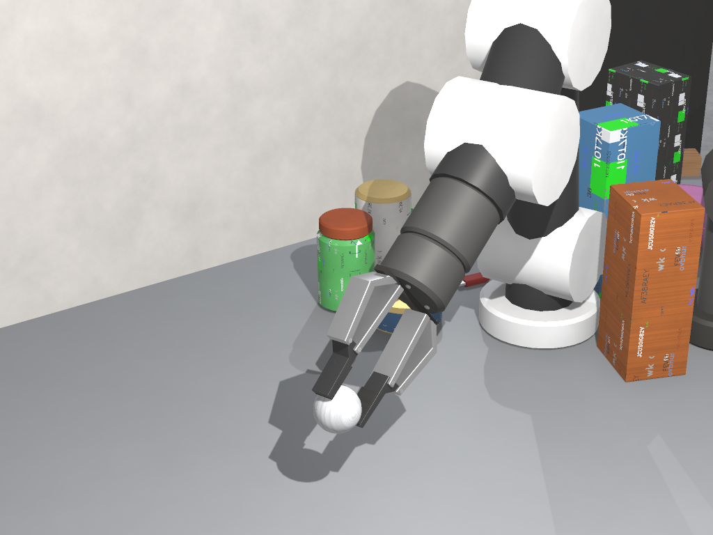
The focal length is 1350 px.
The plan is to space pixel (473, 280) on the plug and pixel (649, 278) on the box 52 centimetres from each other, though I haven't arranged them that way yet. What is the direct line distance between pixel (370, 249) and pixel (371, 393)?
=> 35.2 centimetres
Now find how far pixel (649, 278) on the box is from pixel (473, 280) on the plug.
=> Somewhere around 29.5 centimetres.
